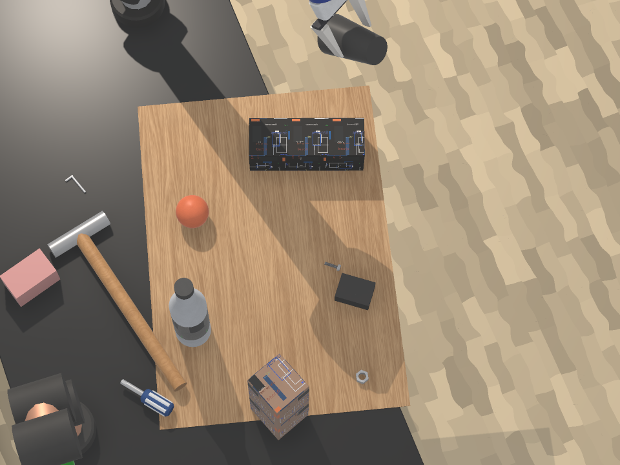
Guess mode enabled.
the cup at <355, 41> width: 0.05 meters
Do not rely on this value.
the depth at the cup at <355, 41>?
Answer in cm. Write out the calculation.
Physical span ≈ 5.8 cm
Edges: (346, 58), (362, 26)
Span in pixels = √((362 - 346)² + (58 - 26)²) = 36 px
Focal length ≈ 1520 px
Depth = focal length · physical span / span in pixels = 1520 · 5.8 / 36 = 244.9 cm
